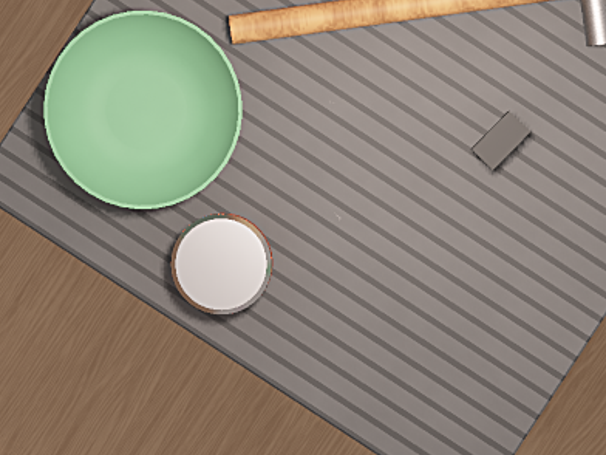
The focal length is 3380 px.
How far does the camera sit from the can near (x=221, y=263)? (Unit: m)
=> 2.85
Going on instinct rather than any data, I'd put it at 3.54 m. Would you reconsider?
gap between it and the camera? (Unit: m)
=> 2.85
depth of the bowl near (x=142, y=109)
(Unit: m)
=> 2.88
